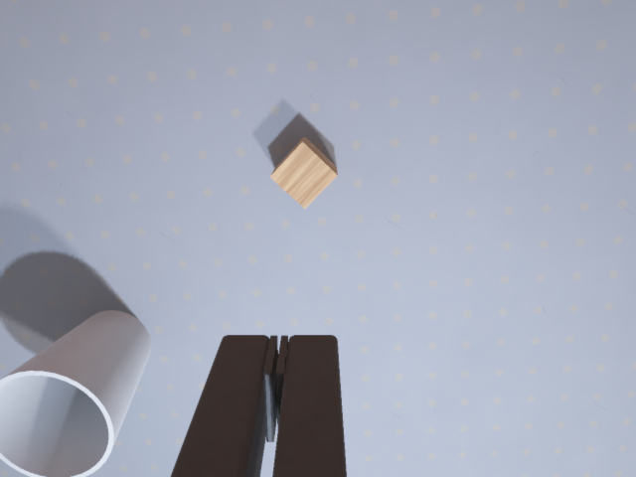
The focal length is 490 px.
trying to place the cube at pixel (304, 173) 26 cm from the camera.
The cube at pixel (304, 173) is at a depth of 31.3 cm.
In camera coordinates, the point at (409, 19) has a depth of 31.3 cm.
